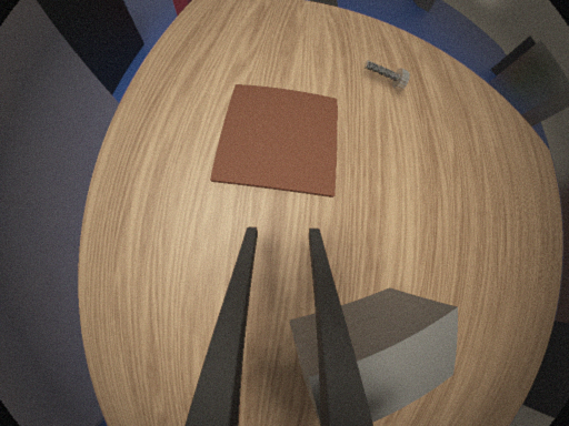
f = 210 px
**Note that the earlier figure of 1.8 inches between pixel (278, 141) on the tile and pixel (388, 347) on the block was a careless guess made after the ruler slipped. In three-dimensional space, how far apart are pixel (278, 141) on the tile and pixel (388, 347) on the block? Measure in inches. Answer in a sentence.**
Measured point to point, pixel (278, 141) on the tile and pixel (388, 347) on the block are 5.4 inches apart.

